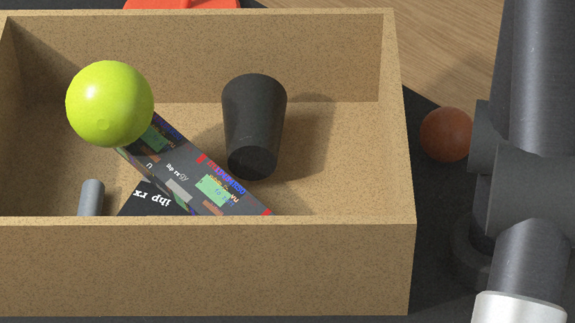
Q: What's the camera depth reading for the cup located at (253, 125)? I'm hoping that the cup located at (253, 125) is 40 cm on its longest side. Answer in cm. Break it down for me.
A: True size: about 11.2 cm
Opposite edges: (254, 73), (254, 180)
Size in pixels = 180 - 73 = 107 px
Focal length: about 1130 px
Depth = focal length * true size / size in pixels = 1130 * 11.2 / 107 = 118.3 cm
